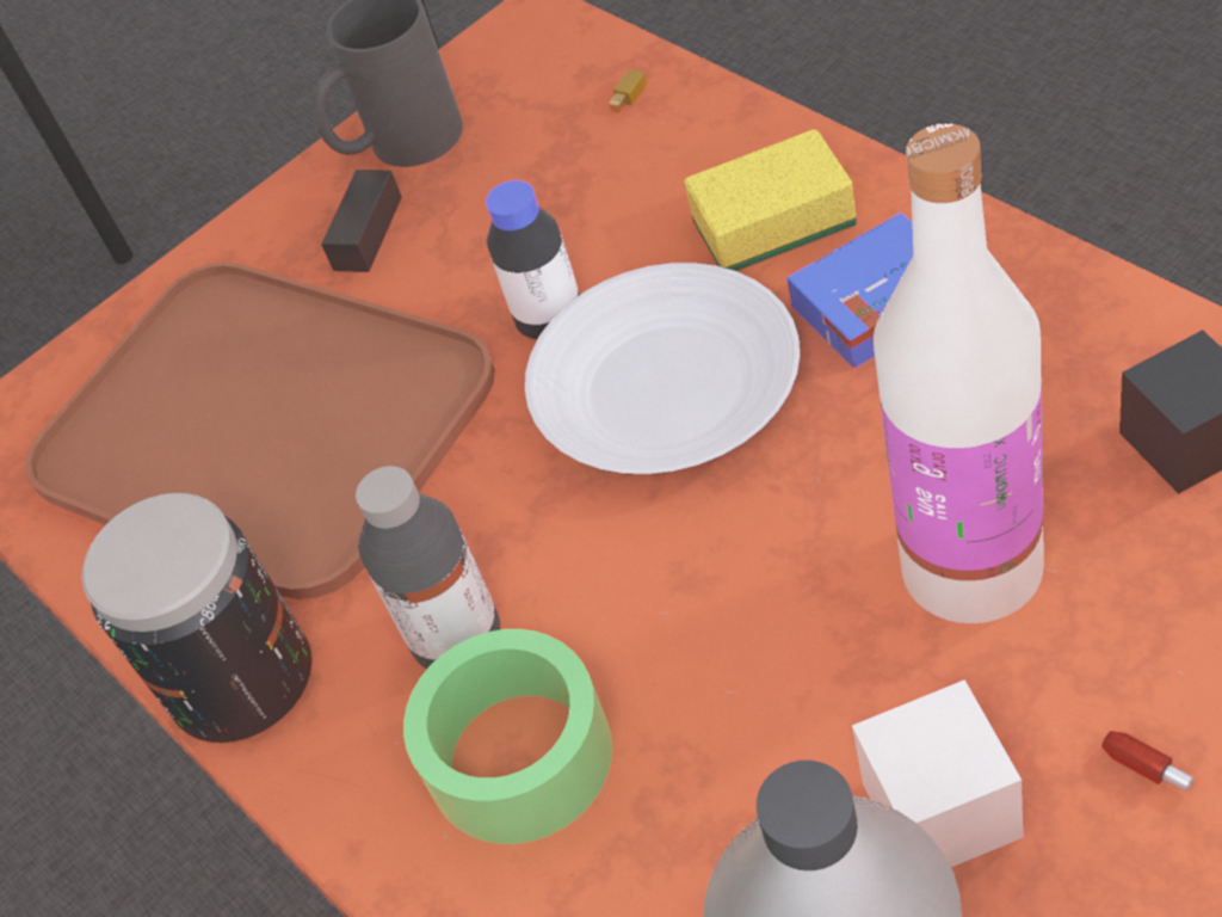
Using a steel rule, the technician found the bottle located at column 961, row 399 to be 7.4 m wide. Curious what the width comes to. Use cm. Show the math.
7.4 m can't be right, so I'll go by the picture.
Distance ≈ 79.8 cm
Opposite edges: (877, 375), (1040, 371)
Span in pixels = √((1040 − 877)² + (375 − 371)²) = 163 px
Focal length ≈ 1730 px
Actual span = distance × span in pixels / focal length = 79.8 × 163 / 1730 = 7.5 cm
